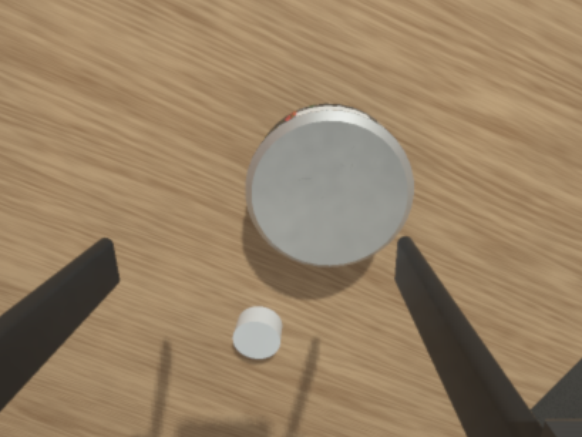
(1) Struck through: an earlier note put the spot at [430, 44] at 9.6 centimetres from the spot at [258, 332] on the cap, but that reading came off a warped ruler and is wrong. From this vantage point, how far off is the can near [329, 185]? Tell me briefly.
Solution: It's 16.4 centimetres away.
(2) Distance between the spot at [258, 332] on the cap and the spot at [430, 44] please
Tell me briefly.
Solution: Roughly 20.1 centimetres.
